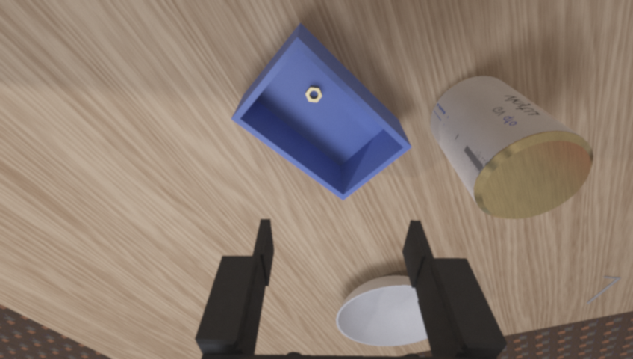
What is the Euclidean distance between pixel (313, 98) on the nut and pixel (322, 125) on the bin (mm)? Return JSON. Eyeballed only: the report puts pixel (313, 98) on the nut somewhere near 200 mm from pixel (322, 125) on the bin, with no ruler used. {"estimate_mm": 30}
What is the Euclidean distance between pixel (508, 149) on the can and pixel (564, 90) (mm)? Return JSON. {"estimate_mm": 151}
